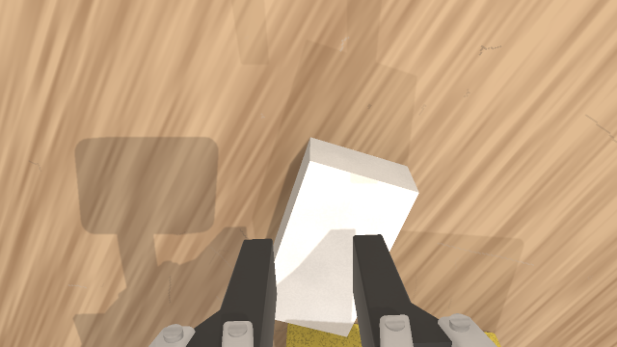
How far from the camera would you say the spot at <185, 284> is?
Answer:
around 20.3cm
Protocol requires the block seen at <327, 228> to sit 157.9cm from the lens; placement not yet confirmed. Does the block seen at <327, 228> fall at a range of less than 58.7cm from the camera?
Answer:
yes
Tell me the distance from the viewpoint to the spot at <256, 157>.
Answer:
around 17.3cm
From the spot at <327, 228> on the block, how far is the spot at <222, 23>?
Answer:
around 8.3cm
